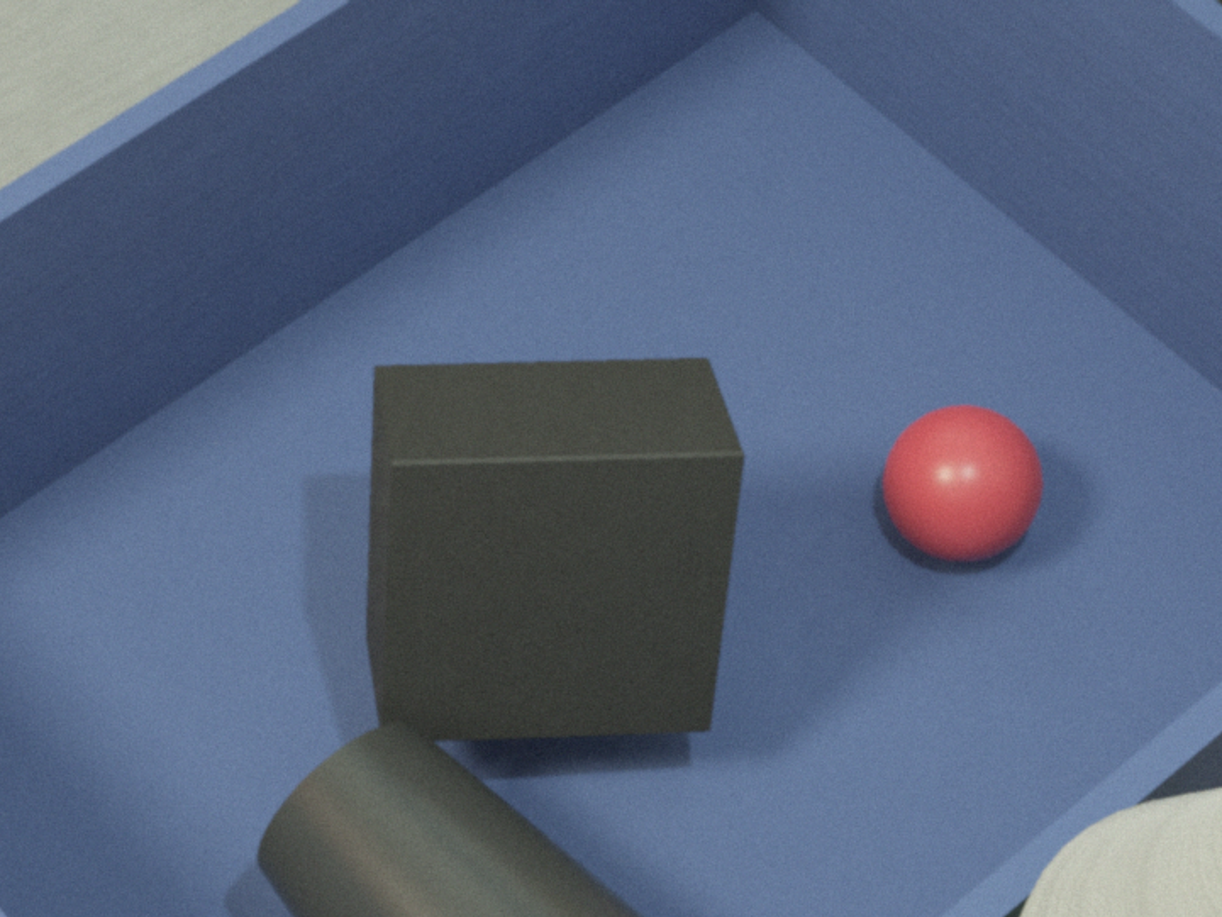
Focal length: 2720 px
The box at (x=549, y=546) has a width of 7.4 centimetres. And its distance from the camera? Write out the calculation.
True size = 7.4 cm (your figure)
Edges: (368, 549), (733, 549)
Apparent size = 733 - 368 = 365 px
Depth = focal length * true size / apparent size = 2720 * 7.4 / 365 = 55.1 cm
